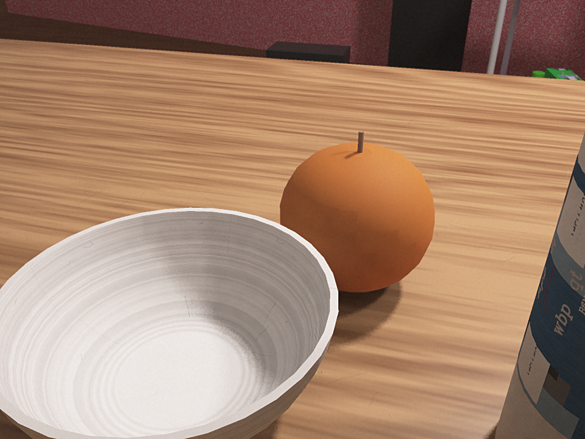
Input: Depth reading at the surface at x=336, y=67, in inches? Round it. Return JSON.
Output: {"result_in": 24}
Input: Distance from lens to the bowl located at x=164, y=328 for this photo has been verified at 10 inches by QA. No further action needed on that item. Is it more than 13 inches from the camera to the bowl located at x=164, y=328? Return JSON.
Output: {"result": false}
